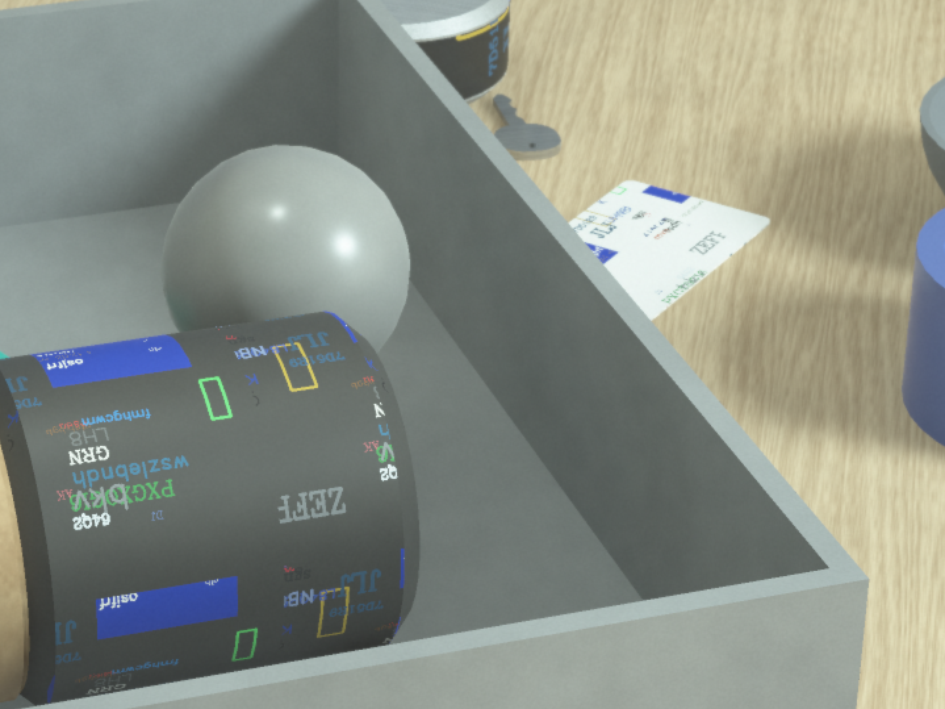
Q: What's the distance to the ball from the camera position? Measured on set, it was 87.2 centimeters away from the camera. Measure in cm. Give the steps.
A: Depth = 87.2 cm (from the question)
There's nothing to calculate: the depth is 87.2 cm.
